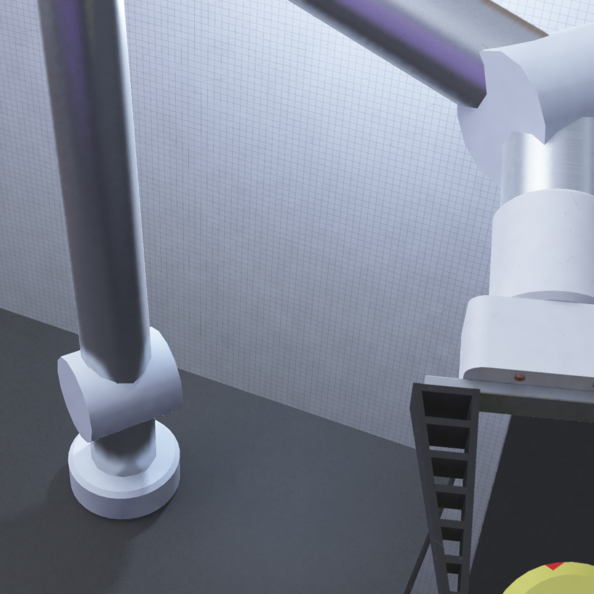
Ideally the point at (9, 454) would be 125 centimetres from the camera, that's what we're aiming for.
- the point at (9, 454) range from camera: 102 centimetres
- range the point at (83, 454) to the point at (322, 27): 52 centimetres
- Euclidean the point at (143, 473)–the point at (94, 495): 4 centimetres
